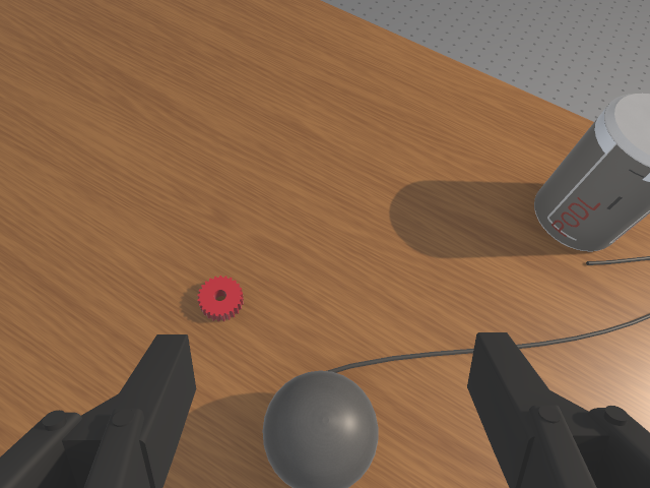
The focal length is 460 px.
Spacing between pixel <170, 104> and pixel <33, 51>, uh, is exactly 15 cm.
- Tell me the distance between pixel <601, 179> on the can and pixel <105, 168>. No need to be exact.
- 38 cm
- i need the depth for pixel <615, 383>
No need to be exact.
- 32 cm
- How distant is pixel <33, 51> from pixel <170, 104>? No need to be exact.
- 15 cm
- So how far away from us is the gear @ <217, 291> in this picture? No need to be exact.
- 32 cm
